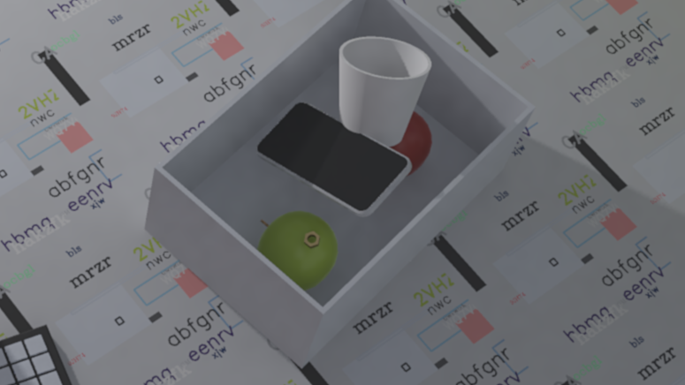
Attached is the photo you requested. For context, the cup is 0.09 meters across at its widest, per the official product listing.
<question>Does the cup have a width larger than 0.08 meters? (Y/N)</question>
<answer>Y.</answer>
